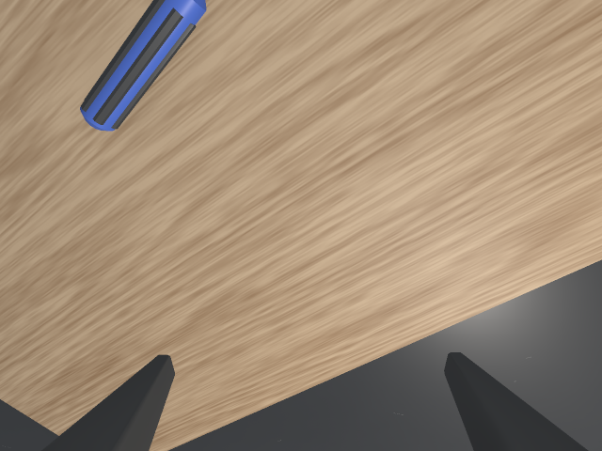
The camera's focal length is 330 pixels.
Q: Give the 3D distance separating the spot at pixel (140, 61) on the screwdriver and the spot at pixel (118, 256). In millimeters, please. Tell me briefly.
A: 110 millimetres or so.
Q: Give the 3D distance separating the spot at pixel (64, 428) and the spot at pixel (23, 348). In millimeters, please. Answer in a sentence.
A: My estimate is 89 millimetres.
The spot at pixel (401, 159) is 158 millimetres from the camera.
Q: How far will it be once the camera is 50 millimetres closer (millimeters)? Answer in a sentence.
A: It works out to 108 millimetres.
